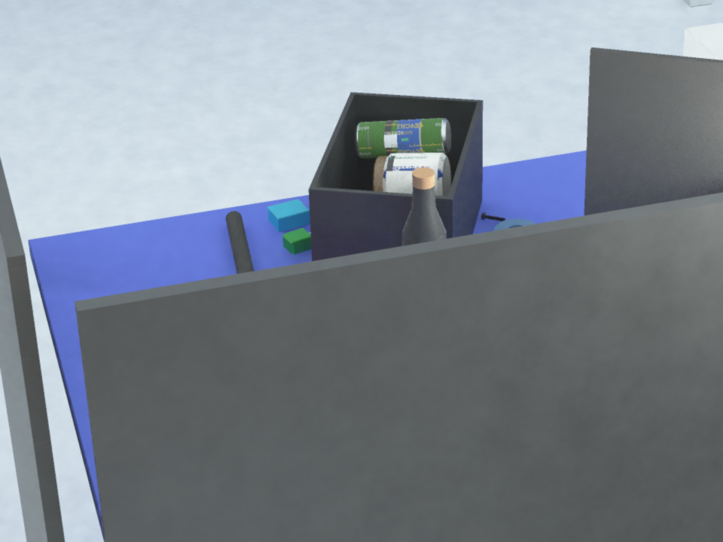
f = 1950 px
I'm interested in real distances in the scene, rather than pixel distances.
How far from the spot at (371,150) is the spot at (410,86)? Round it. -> A straight line from the spot at (410,86) to the spot at (371,150) would be 2.2m long.
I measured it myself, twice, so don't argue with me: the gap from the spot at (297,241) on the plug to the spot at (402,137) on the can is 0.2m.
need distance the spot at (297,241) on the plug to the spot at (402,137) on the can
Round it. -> The 3D distance between the spot at (297,241) on the plug and the spot at (402,137) on the can comes to 0.2m.
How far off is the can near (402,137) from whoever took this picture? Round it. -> The can near (402,137) is at a depth of 2.6m.
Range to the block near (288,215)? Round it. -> The depth of the block near (288,215) is 2.7m.
